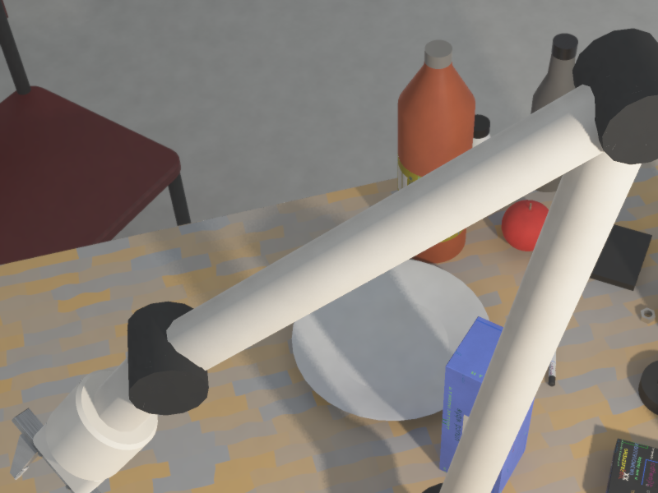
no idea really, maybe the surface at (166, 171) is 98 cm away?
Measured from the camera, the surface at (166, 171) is 197 cm away.
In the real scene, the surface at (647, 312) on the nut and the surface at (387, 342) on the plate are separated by 32 cm, point to point.
